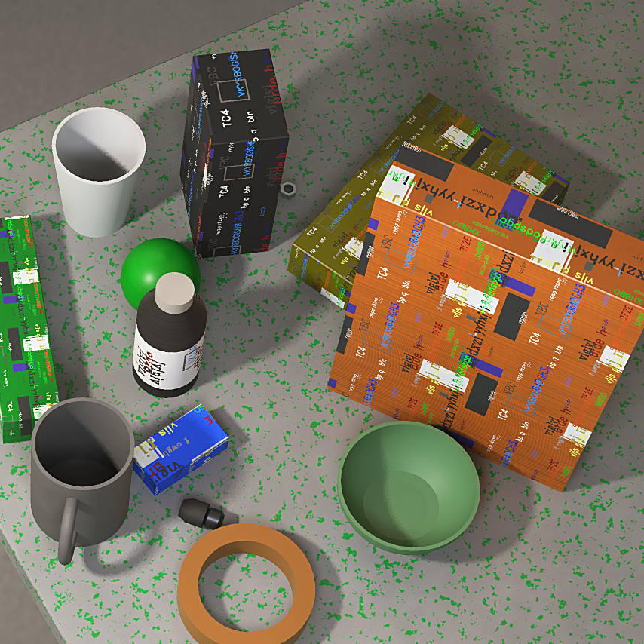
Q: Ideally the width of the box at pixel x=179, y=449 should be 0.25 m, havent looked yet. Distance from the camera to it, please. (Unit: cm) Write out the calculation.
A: Real span ≈ 4.1 cm
Opposite edges: (164, 428), (192, 471)
Span in pixels = √((192 - 164)² + (471 - 428)²) = 51 px
Focal length ≈ 2170 px
Depth = focal length · real span / span in pixels = 2170 · 4.1 / 51 = 174.5 cm
